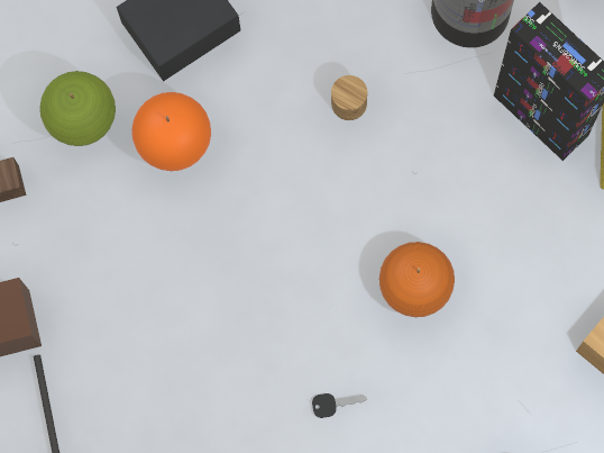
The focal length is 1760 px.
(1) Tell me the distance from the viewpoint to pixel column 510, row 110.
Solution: 1.65 m.
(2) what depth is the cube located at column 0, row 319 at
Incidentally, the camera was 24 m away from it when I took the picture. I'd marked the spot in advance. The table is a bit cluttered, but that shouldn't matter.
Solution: It looks closer to 1.56 m, so I'd double-check that 24 m.
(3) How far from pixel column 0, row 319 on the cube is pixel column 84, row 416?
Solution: 0.12 m.
